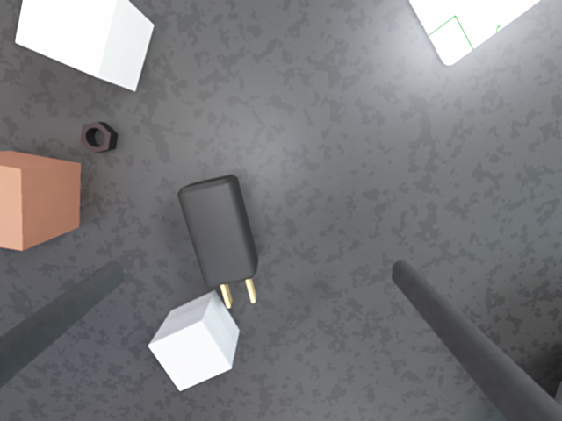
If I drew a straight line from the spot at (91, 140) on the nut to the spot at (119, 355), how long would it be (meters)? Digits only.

0.12

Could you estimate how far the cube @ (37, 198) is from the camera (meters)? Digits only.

0.12

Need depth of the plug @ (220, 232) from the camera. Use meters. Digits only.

0.12

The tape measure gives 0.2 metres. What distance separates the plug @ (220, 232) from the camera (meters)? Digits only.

0.2

